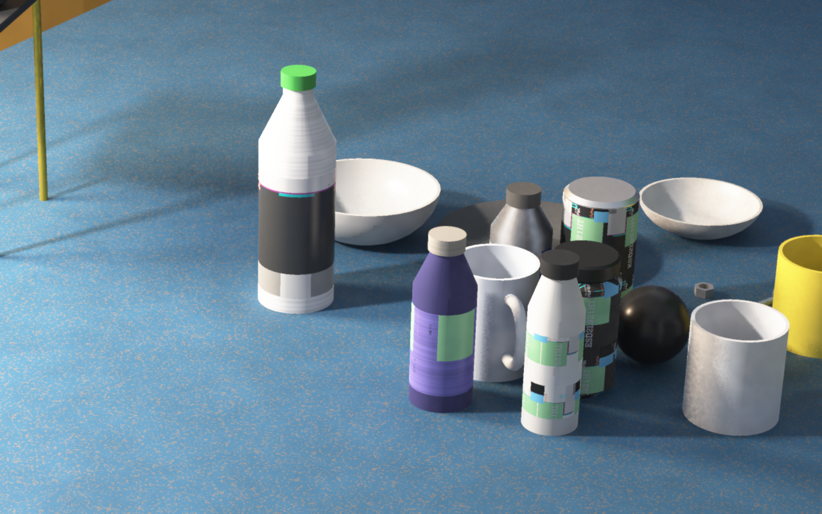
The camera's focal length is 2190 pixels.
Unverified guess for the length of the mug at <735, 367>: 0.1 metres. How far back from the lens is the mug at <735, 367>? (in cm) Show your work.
Physical span ≈ 11.3 cm
Edge pixels: (727, 434), (742, 300)
Span in pixels = sqrt((742 - 727)^2 + (434 - 300)^2) = 135 px
Distance from the camera = focal length * physical span / span in pixels = 2190 * 11.3 / 135 = 183.3 cm
